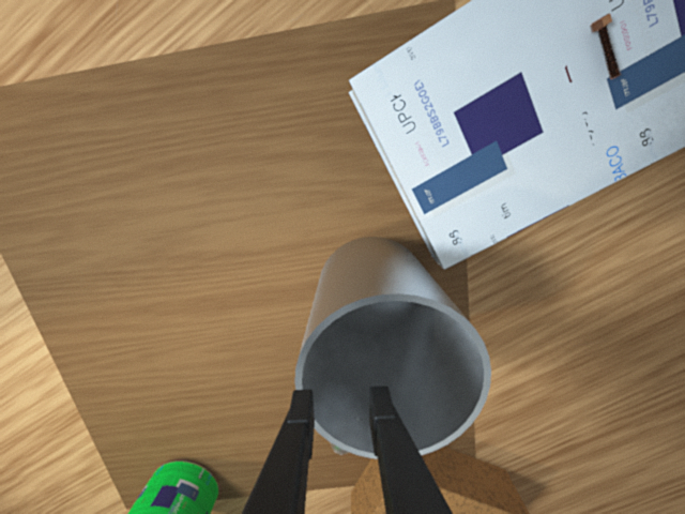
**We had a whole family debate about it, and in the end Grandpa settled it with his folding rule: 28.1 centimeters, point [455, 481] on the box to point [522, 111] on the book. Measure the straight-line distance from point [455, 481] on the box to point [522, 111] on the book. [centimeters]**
28.1

